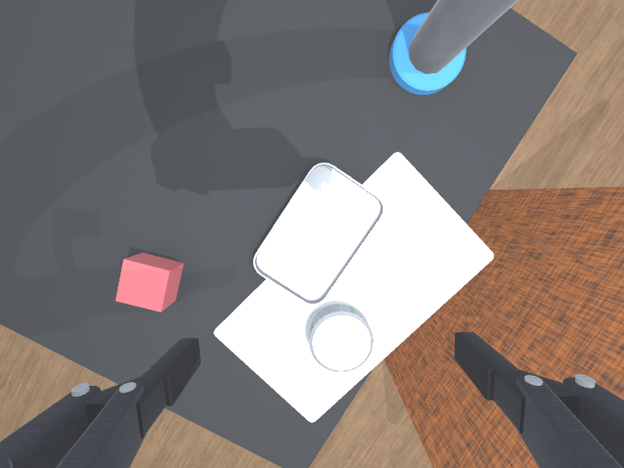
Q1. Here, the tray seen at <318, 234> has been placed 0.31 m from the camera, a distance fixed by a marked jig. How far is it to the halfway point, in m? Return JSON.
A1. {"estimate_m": 0.155}

